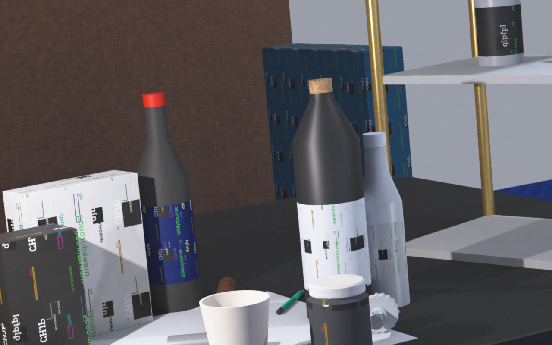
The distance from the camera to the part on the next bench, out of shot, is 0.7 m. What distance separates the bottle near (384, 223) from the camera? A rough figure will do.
Around 1.9 m.

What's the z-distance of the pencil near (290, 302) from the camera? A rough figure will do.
Looks like 2 m.

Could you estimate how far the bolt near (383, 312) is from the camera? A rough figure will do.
Roughly 1.8 m from the viewpoint.

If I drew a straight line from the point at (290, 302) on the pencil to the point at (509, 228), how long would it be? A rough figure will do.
My estimate is 0.5 m.

